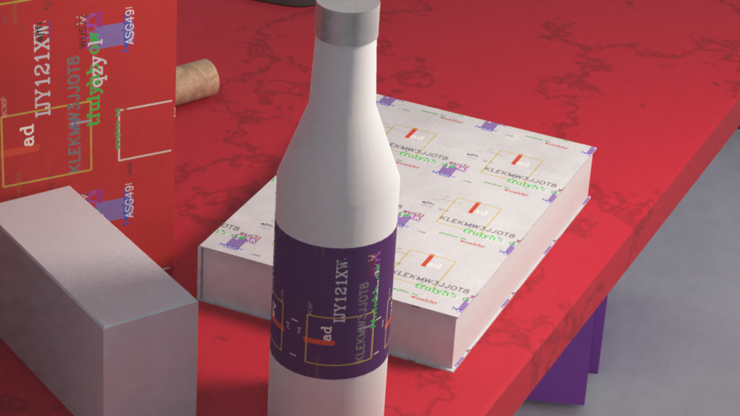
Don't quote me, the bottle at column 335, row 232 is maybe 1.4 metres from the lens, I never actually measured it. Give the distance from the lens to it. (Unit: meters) The bottle at column 335, row 232 sits 1.037 metres from the camera.
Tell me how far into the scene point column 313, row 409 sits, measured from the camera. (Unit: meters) Measured from the camera, point column 313, row 409 is 1.087 metres away.
